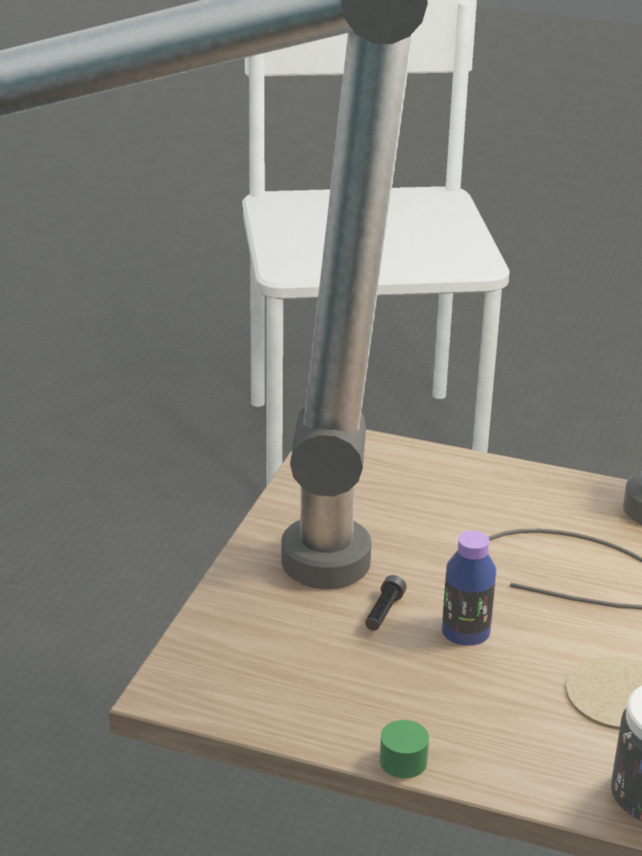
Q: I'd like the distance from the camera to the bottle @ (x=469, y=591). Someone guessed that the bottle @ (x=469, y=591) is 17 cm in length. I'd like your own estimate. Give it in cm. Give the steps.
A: True size ≈ 11.8 cm
Edge pixels: (465, 644), (474, 531)
Apparent size = √((474 - 465)² + (644 - 531)²) = 113 px
Focal length ≈ 1510 px
Depth = focal length · true size / apparent size = 1510 · 11.8 / 113 = 157.7 cm
